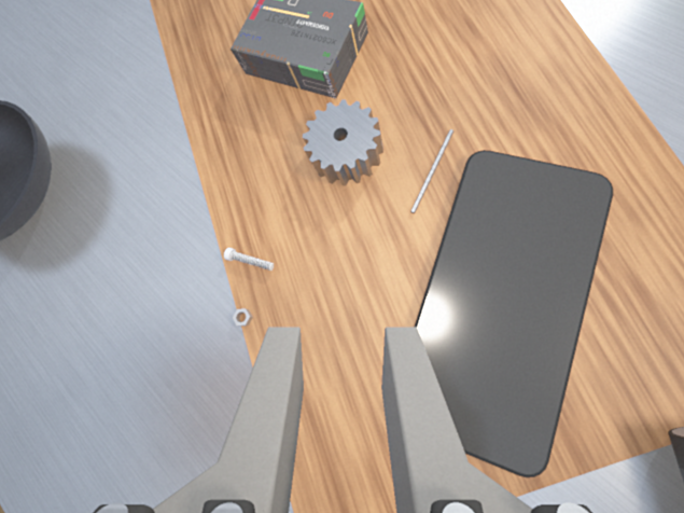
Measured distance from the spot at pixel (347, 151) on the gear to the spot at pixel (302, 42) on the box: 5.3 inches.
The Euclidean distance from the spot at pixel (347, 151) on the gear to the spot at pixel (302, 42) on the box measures 5.3 inches.
